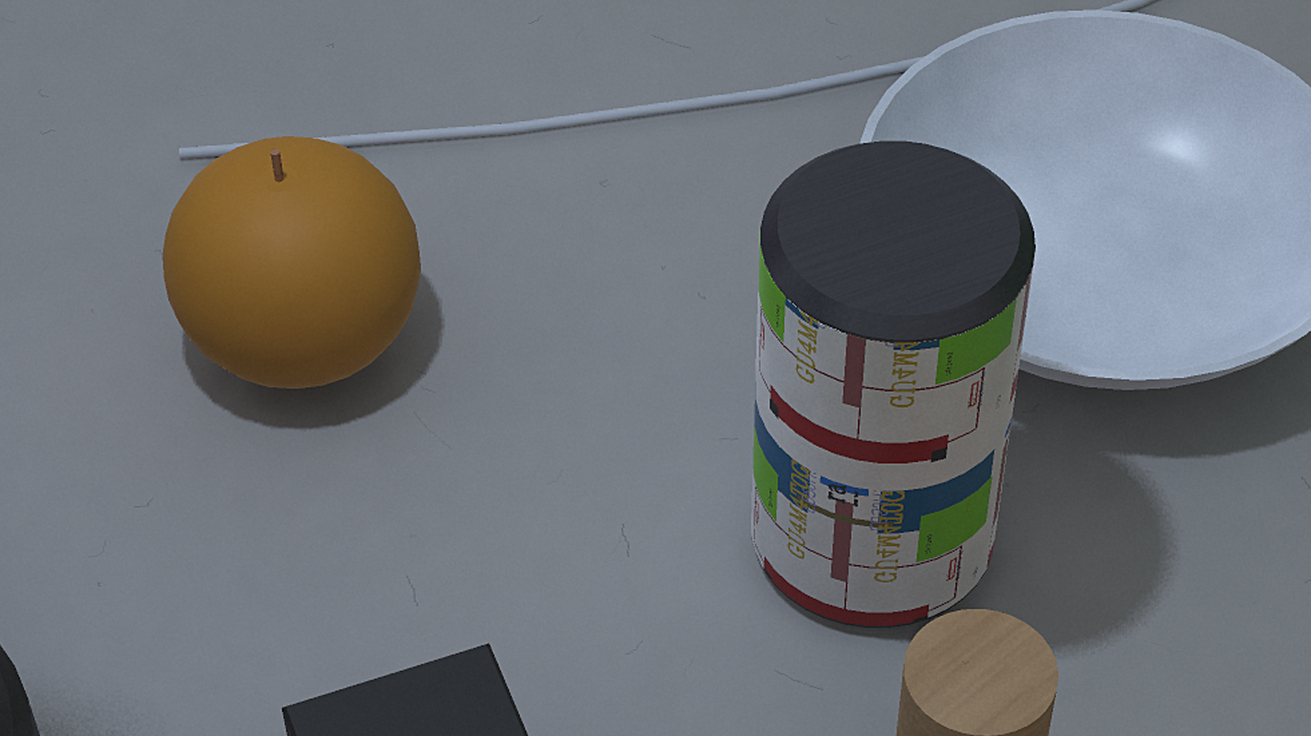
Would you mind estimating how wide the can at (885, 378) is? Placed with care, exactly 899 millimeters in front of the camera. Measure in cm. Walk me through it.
Depth ≈ 89.9 cm, as given
Edge pixels: (756, 366), (1013, 401)
Size in pixels = √((1013 - 756)² + (401 - 366)²) = 259 px
Focal length ≈ 2790 px
Physical size = depth × size in pixels / focal length = 89.9 × 259 / 2790 = 8.3 cm
